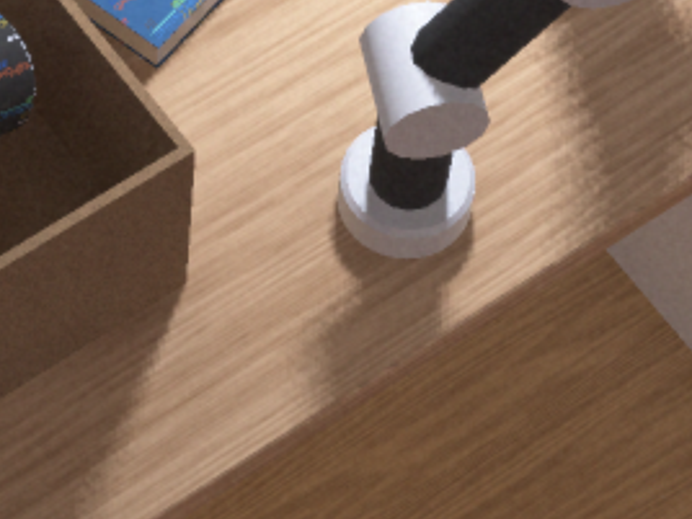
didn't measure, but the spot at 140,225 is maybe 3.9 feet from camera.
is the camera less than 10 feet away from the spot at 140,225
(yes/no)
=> Yes.
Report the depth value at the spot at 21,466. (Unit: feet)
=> 8.1
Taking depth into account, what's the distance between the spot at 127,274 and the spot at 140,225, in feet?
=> 0.2
